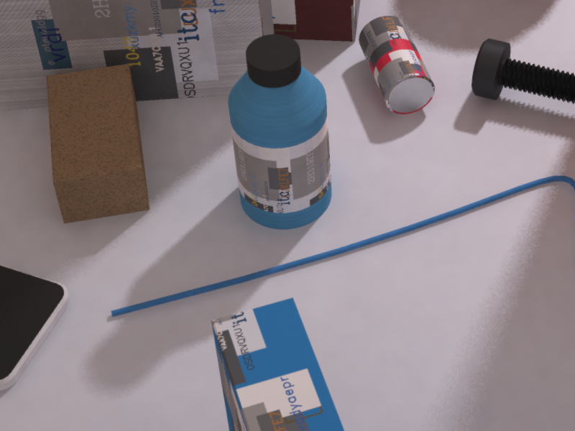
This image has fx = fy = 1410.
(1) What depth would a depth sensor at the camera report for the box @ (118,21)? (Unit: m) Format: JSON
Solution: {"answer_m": 0.87}
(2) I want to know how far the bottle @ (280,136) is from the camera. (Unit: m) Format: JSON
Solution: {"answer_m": 0.787}
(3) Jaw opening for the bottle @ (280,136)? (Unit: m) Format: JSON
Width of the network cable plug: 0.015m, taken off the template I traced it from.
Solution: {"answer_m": 0.055}
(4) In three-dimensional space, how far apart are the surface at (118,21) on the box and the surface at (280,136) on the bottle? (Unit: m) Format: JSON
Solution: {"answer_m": 0.153}
